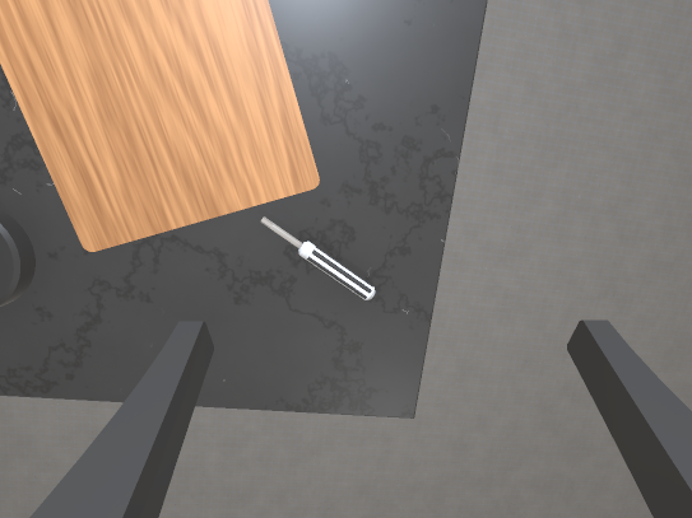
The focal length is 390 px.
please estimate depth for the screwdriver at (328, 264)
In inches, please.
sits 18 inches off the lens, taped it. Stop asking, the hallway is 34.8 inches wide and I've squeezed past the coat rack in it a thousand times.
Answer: 18
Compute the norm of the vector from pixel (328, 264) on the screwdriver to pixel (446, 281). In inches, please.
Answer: 43.2
